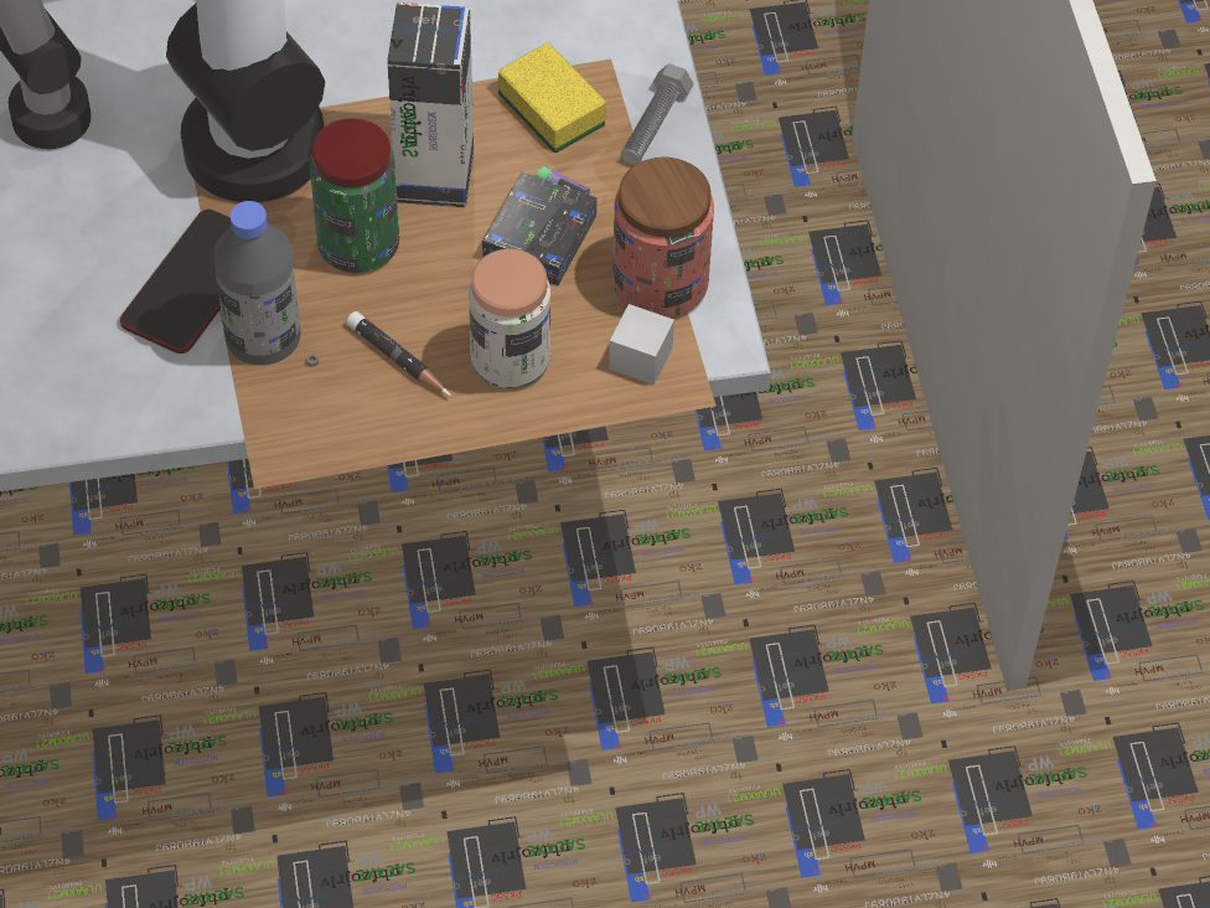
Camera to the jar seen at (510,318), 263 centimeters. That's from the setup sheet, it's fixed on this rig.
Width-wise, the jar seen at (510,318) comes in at 7 centimeters.
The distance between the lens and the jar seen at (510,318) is 263 centimeters.
